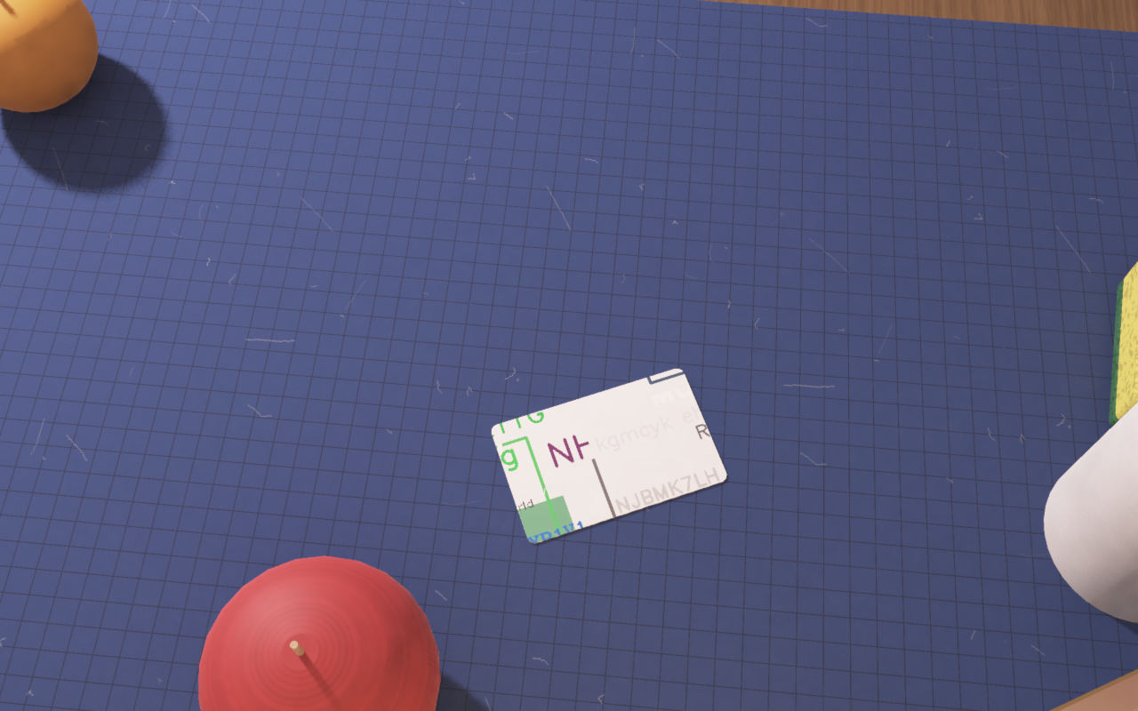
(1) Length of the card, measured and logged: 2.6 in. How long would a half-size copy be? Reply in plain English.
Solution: That would be 1.3 in.
